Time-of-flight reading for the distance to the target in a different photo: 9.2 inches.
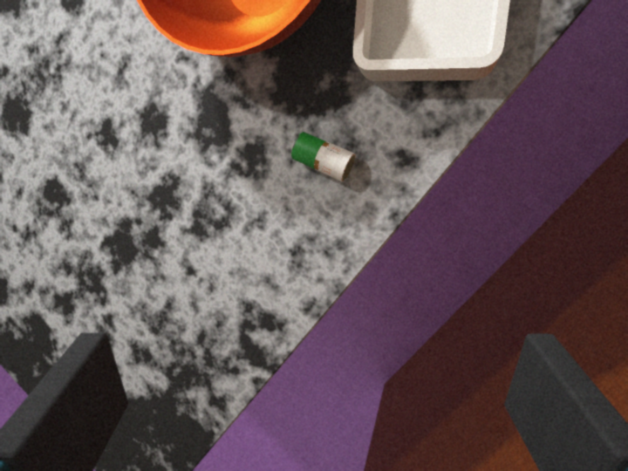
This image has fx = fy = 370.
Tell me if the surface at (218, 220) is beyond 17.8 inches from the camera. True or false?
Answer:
False.
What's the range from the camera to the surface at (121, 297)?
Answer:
Maybe 16.9 inches.
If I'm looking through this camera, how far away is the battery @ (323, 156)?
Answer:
That's 12.3 inches.
